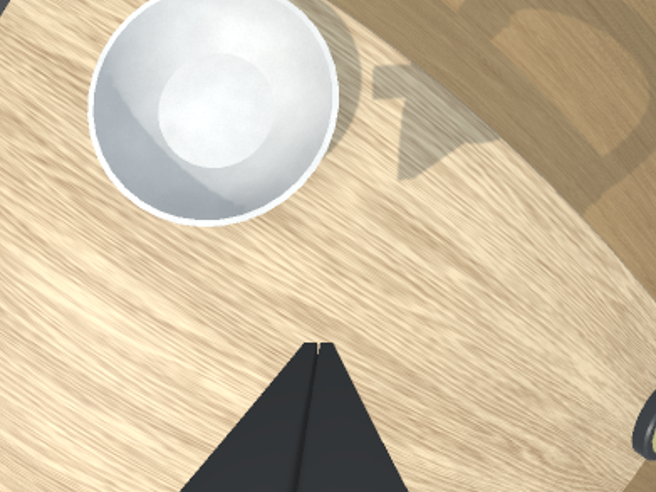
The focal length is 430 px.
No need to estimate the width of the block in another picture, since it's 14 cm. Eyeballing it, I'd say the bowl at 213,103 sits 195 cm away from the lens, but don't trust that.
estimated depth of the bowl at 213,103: 22 cm
